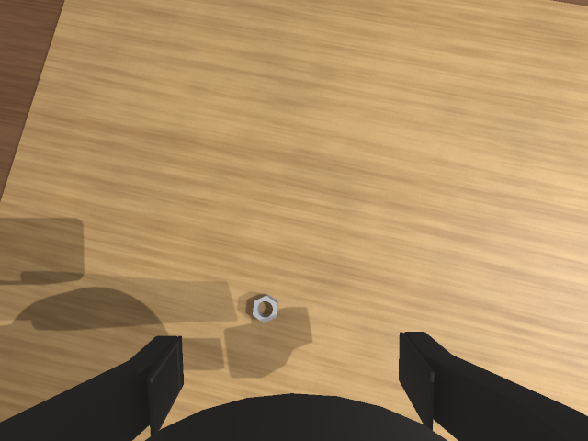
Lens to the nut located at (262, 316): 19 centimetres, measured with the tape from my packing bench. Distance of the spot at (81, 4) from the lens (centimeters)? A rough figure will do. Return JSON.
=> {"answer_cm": 22}
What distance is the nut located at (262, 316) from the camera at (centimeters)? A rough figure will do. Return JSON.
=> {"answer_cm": 19}
